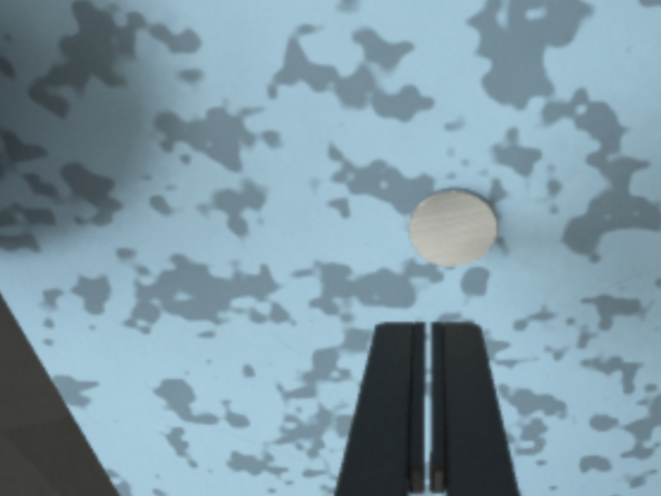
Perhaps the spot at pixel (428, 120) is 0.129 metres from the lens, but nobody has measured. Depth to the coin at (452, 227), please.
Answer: 0.129 metres.
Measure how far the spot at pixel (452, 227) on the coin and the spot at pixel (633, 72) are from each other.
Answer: 0.045 metres.
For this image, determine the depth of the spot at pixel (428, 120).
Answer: 0.119 metres.
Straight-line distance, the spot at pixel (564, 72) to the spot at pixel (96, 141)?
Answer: 0.088 metres.
